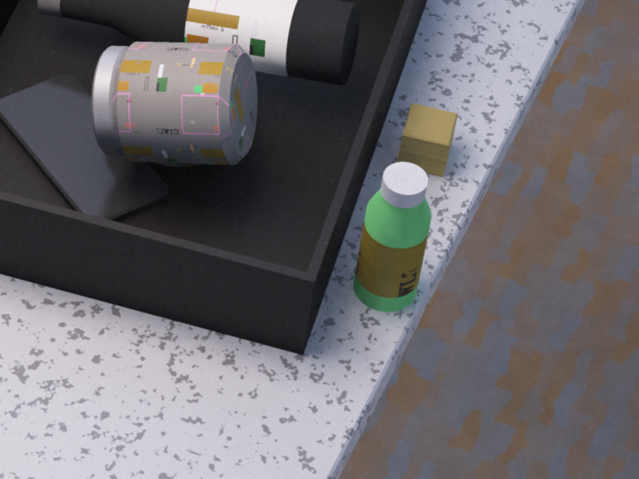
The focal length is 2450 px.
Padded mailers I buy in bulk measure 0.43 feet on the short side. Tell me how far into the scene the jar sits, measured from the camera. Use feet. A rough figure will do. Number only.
5
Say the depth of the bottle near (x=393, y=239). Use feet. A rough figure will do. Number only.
5
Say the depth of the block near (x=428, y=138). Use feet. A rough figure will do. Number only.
6
